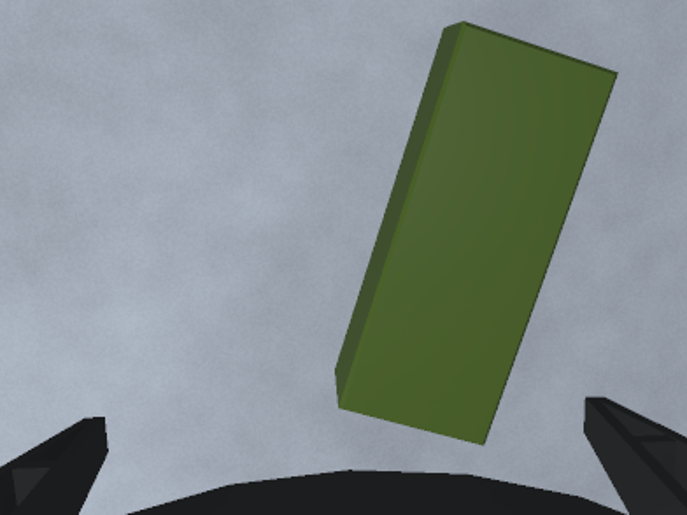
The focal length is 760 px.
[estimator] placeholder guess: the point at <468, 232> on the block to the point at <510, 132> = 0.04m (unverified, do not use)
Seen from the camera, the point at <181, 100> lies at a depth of 0.2m.
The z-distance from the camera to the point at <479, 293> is 0.19m.
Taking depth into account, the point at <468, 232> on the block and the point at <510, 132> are 0.03m apart.
